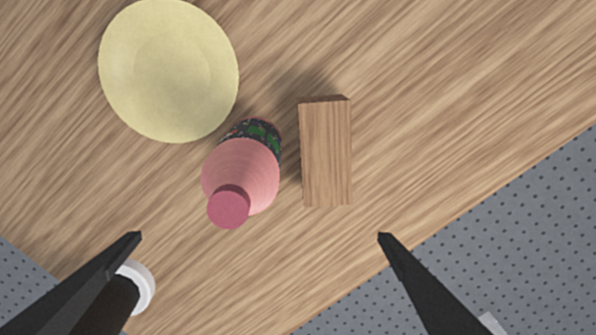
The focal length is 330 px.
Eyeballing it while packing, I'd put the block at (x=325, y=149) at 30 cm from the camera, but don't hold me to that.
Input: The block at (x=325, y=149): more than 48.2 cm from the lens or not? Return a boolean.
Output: False
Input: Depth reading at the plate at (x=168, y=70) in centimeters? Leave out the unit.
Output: 37.4
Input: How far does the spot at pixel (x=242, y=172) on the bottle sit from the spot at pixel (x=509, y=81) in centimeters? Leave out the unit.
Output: 34.1
